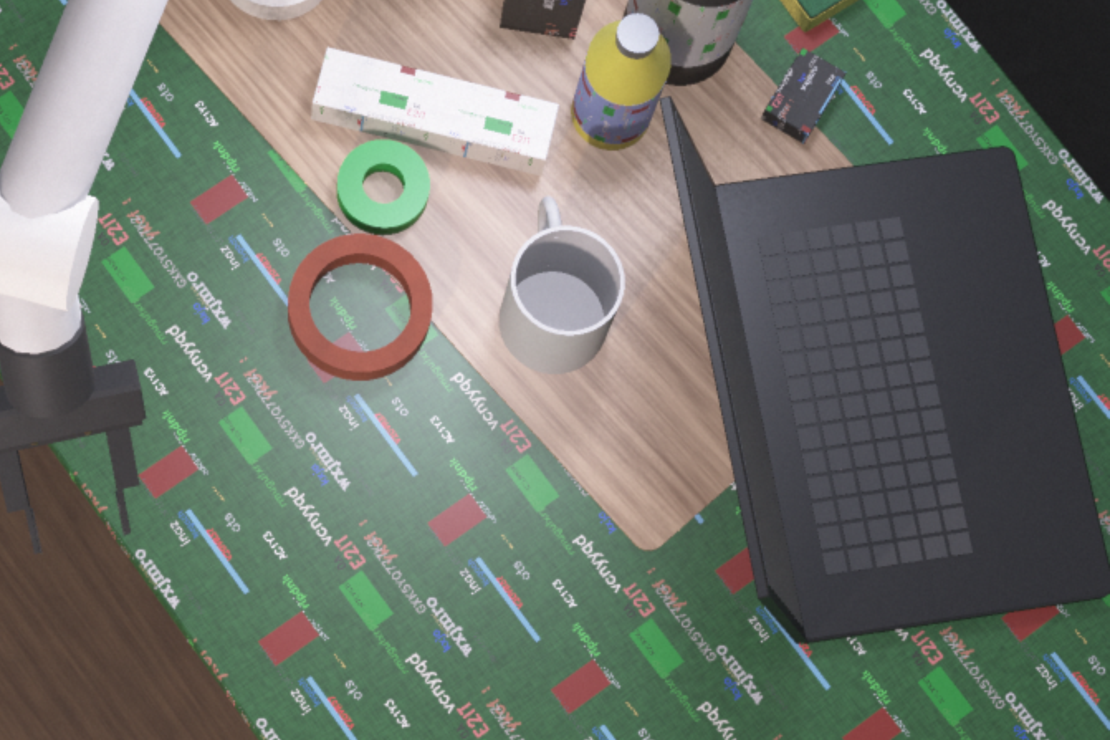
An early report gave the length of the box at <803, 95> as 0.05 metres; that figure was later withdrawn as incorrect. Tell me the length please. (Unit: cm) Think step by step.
Distance ≈ 231.4 cm
Endpoints: (782, 130), (824, 60)
Span in the image = √((824 - 782)² + (130 - 60)²) = 82 px
Focal length ≈ 3030 px
Physical span = distance × span in the image / focal length = 231.4 × 82 / 3030 = 6.3 cm
